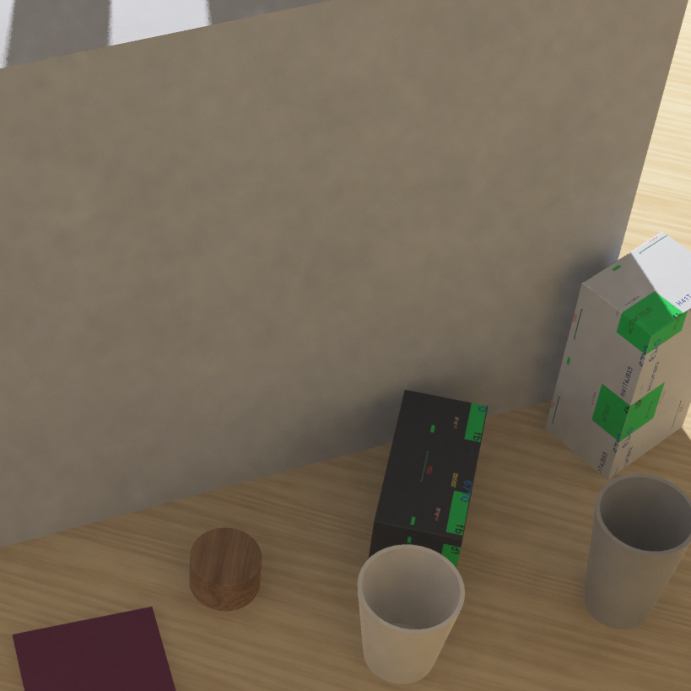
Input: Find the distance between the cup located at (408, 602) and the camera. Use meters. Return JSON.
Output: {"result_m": 1.25}
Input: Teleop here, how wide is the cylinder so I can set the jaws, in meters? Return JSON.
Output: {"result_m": 0.05}
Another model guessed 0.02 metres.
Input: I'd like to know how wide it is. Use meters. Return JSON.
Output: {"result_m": 0.05}
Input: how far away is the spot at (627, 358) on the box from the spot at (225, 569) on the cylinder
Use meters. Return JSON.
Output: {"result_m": 0.32}
